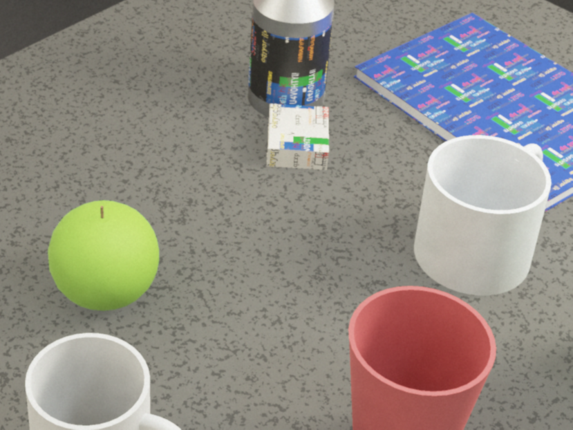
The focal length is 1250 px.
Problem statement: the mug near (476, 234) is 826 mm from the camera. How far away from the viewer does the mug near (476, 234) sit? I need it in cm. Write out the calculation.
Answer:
Distance from the camera = 82.6 cm, as given
Answer: 82.6 cm
